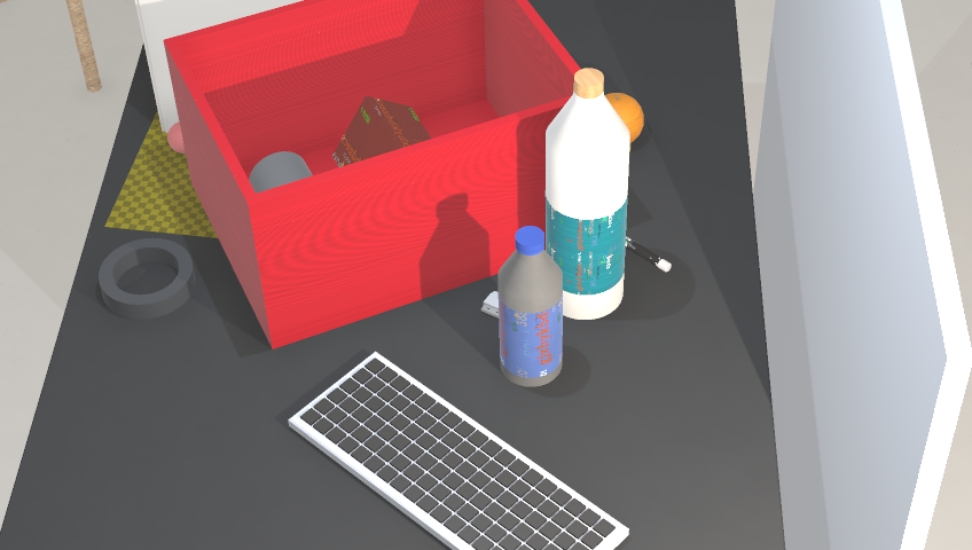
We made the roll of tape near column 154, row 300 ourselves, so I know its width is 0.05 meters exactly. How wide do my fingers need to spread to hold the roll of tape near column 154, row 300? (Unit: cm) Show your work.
Real size ~ 5.0 cm (as stated)
No estimate is needed, so the answer is 5.0 cm.
